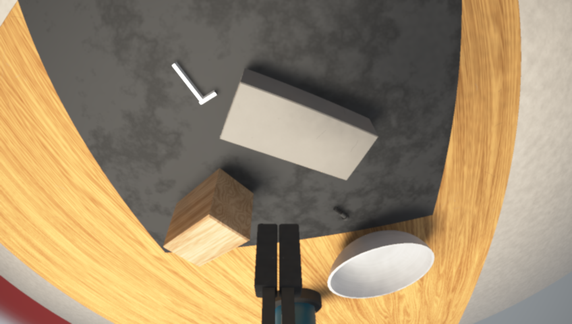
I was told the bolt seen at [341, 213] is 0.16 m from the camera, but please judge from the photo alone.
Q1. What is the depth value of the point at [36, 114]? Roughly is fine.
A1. roughly 0.21 m

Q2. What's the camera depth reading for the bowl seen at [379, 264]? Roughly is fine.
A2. roughly 0.36 m

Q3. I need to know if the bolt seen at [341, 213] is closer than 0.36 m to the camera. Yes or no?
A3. yes

